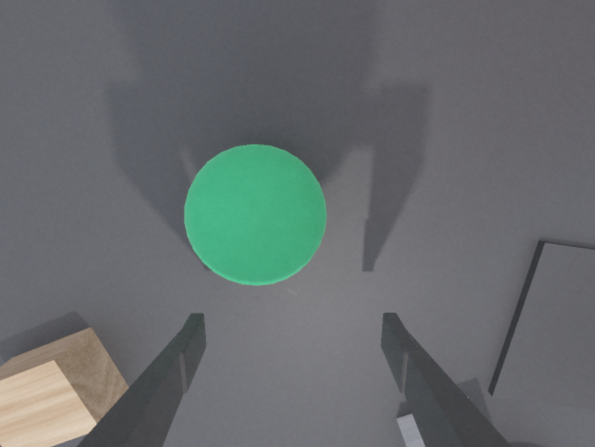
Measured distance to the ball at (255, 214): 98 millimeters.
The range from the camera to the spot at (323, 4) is 131 millimeters.
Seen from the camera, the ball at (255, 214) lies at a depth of 98 millimeters.
